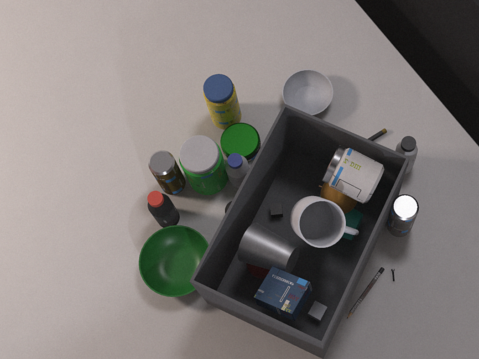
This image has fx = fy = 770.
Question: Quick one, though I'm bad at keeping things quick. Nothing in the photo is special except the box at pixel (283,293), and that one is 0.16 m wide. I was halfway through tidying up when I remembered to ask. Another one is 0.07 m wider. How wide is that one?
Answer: 0.23 m

